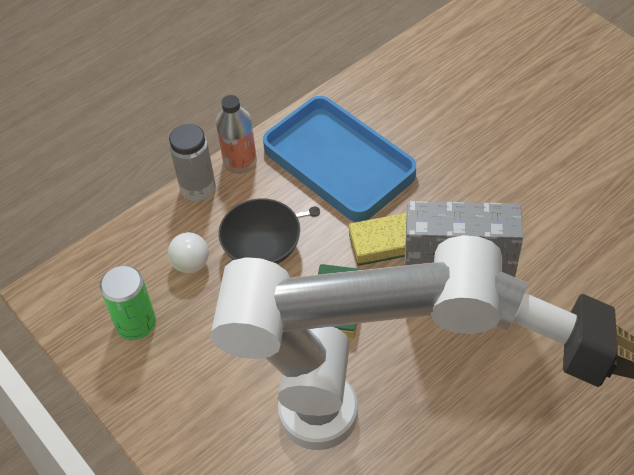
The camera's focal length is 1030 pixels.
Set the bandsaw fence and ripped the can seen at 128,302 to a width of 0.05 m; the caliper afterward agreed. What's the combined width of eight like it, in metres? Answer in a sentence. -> It works out to 0.4 m.
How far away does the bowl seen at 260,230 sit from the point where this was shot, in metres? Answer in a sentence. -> The camera is 1.36 m from the bowl seen at 260,230.
